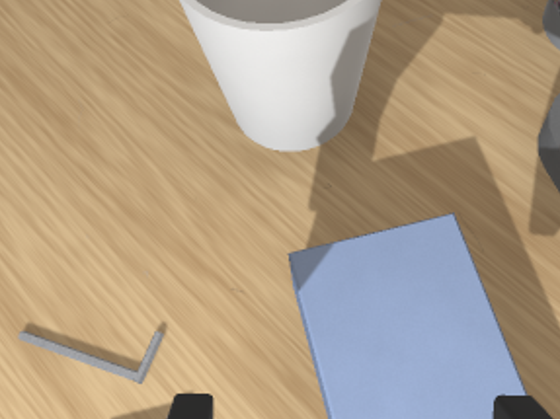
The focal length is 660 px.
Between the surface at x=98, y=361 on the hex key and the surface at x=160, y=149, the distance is 9.8 centimetres.
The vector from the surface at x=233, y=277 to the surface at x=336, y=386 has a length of 7.3 centimetres.
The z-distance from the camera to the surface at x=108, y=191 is 28.2 centimetres.
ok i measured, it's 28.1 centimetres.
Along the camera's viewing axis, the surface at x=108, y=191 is 28.1 centimetres out.
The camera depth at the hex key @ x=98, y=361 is 24 centimetres.
